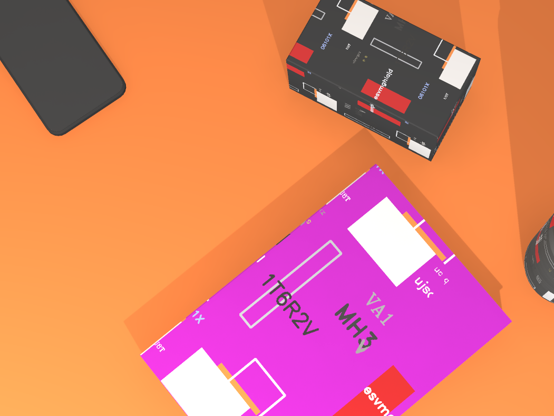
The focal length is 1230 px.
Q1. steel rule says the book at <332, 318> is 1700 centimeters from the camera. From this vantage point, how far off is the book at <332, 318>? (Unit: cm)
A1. I think there's been a mix-up: it looks like 90.7 centimeters, not 1700 centimeters.

